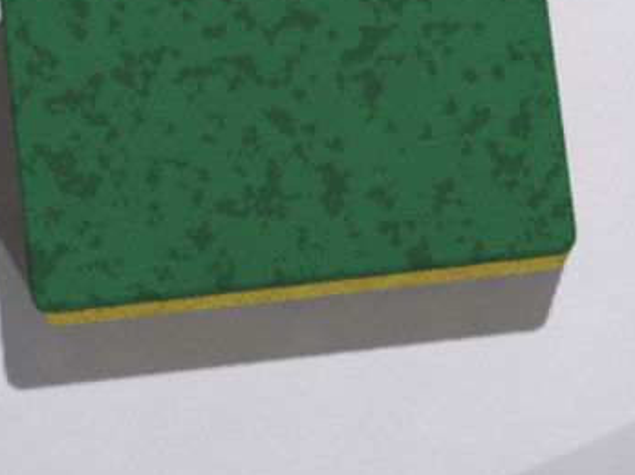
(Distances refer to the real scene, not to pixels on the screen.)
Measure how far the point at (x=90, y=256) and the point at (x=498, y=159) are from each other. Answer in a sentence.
The Euclidean distance from the point at (x=90, y=256) to the point at (x=498, y=159) measures 8.1 cm.

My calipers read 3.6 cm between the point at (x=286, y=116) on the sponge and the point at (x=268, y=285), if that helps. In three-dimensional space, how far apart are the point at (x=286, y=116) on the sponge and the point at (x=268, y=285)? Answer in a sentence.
The straight-line distance between the point at (x=286, y=116) on the sponge and the point at (x=268, y=285) is 3.6 cm.

